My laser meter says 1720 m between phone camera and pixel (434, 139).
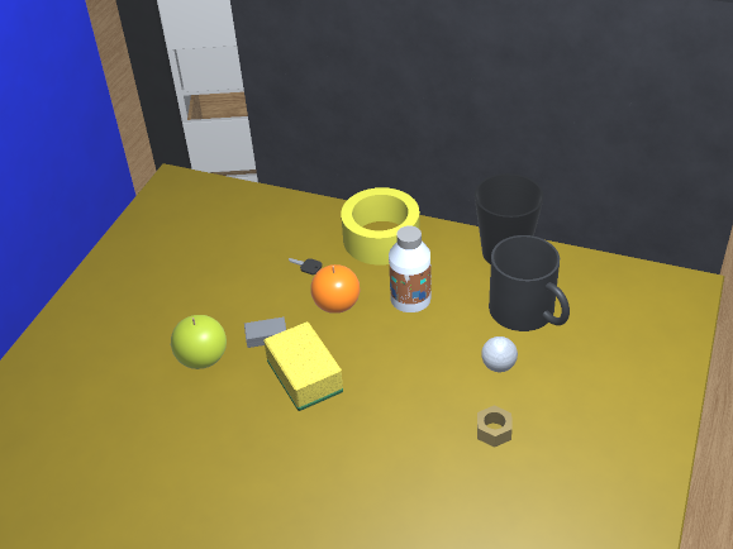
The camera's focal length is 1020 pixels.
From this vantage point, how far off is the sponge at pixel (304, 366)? About 1189 mm.
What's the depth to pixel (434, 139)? Roughly 1720 mm. The 1720 m figure must have the wrong number or unit.
